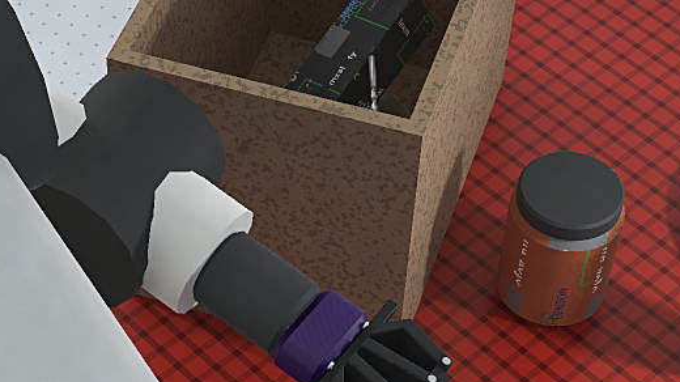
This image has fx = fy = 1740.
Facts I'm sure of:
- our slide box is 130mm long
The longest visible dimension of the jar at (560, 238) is 119mm.
